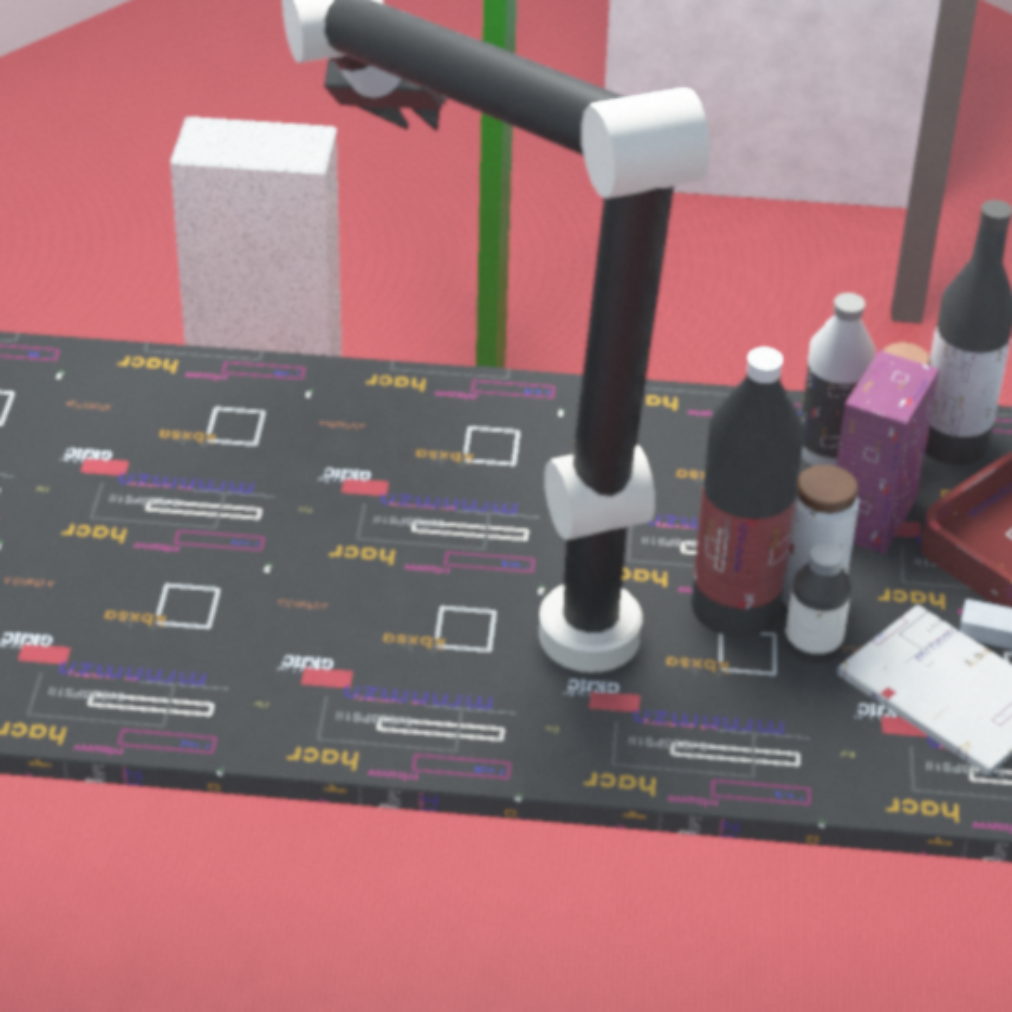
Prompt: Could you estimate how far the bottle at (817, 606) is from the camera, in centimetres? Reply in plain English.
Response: About 229 cm from the camera.

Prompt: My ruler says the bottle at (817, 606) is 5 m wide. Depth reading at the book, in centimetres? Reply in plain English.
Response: Depth: 230 cm.

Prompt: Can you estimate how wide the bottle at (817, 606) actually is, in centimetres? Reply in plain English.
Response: I think there's been a mix-up: it looks like 5 cm, not 5 m.

